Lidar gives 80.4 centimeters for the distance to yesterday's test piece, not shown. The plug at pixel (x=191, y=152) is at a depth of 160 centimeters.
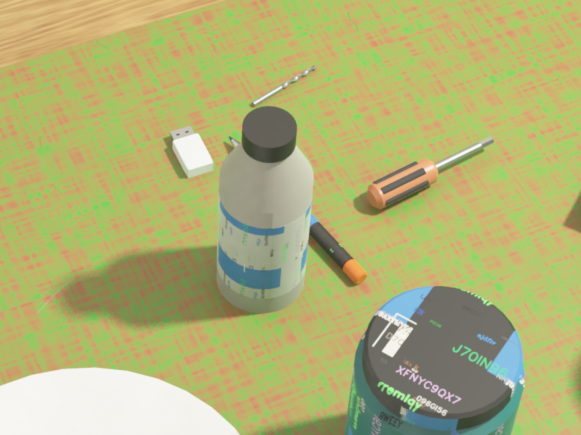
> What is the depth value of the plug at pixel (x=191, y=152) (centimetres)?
From what you told me, 160 centimeters.
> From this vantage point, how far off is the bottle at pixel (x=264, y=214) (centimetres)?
140.9 centimeters.
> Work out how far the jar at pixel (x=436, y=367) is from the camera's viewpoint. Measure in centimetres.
It's 128.7 centimeters away.
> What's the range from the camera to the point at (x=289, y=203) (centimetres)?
That's 140.9 centimeters.
